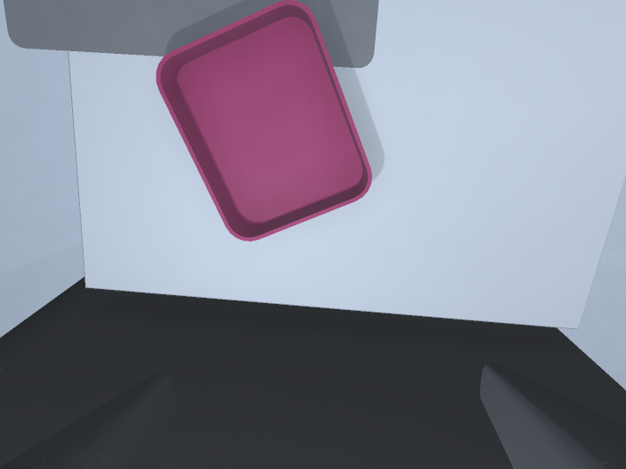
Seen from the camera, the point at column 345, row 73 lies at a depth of 16.4 inches.
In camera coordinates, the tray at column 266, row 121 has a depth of 16.8 inches.
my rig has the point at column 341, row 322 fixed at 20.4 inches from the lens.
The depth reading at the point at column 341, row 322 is 20.4 inches.
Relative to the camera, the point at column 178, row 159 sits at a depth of 17.4 inches.
